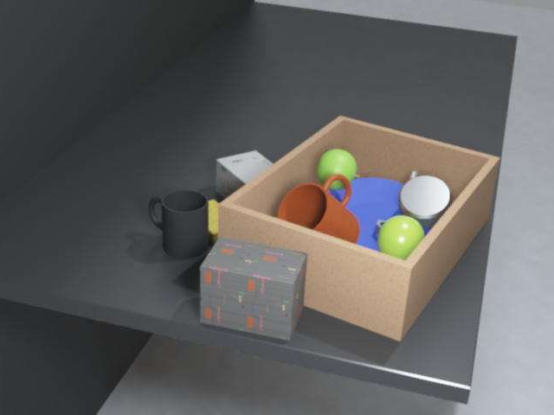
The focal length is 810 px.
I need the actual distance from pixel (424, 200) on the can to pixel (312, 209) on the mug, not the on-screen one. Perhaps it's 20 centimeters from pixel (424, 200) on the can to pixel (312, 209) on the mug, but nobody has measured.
18.1 centimeters
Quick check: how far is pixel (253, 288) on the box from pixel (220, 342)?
10.3 centimeters
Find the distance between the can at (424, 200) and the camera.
128.7 centimeters
